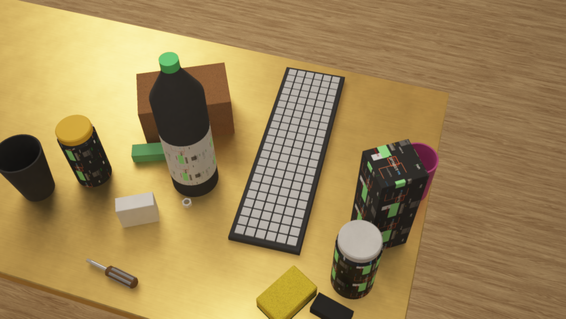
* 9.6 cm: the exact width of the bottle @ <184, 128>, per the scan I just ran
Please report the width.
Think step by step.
Physical span = 9.6 cm (your figure)
So the width is 9.6 cm.
